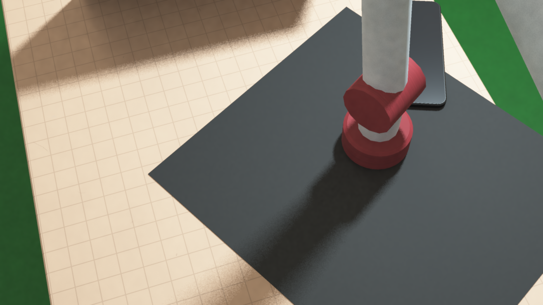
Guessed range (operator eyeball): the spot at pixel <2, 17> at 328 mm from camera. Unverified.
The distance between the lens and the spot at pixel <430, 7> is 898 mm.
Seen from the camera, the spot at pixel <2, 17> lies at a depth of 2058 mm.
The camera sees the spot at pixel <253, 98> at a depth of 841 mm.
